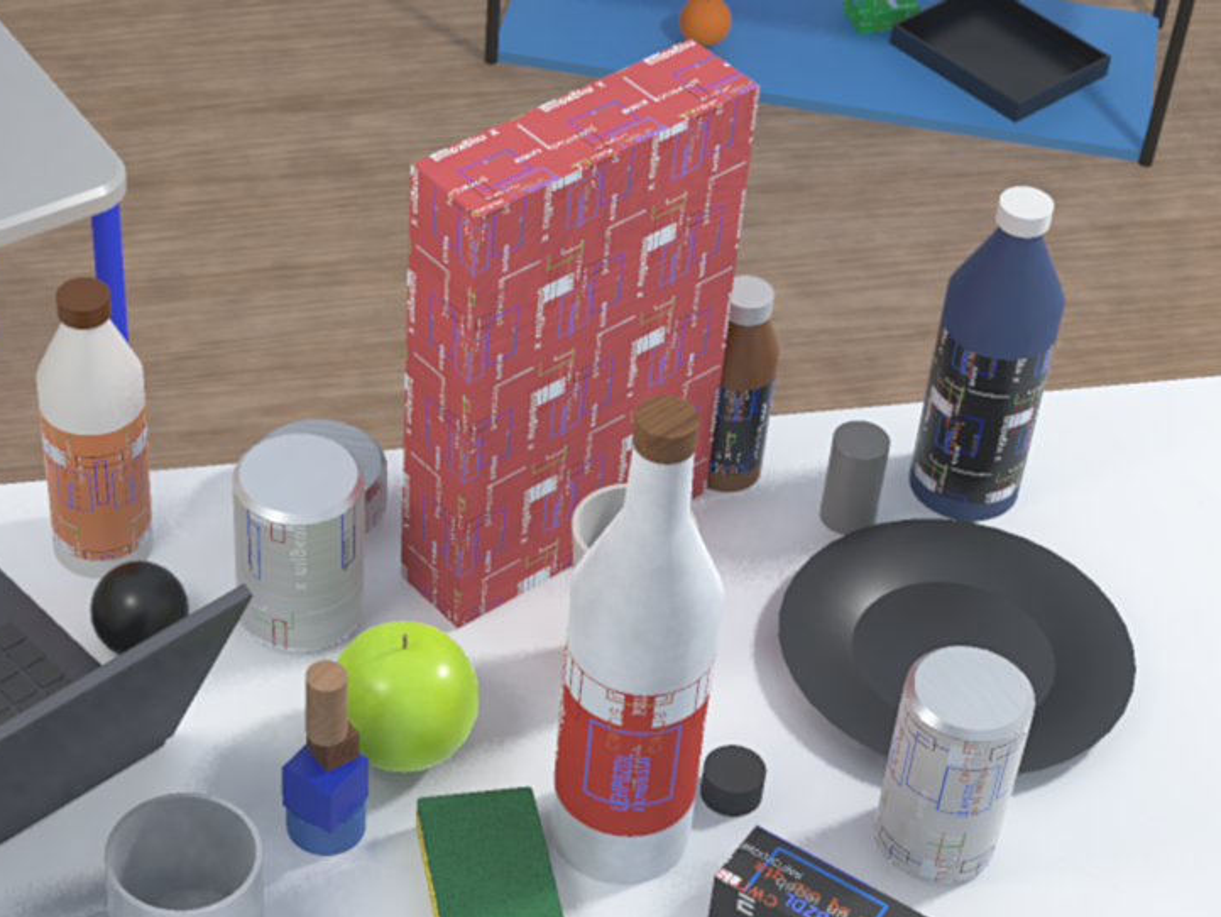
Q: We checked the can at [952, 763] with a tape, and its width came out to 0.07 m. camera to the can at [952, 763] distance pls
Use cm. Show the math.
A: Actual size = 7.0 cm, as given
Opposite edges: (891, 749), (1013, 780)
Size in the image = sqrt((1013 - 891)^2 + (780 - 749)^2) = 126 px
Focal length ≈ 2700 px
Depth = focal length * actual size / size in the image = 2700 * 7.0 / 126 = 150.0 cm
